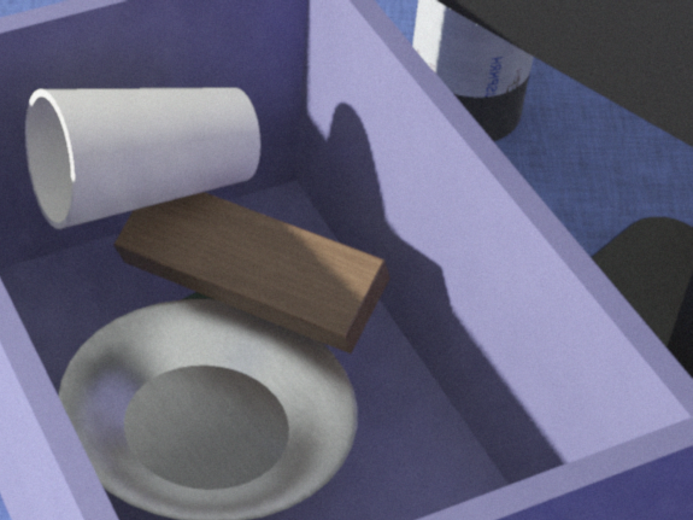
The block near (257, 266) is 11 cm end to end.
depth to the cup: 61.4 cm
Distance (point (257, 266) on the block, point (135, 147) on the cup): 7 cm
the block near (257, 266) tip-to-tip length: 11 cm
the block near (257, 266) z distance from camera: 63.9 cm
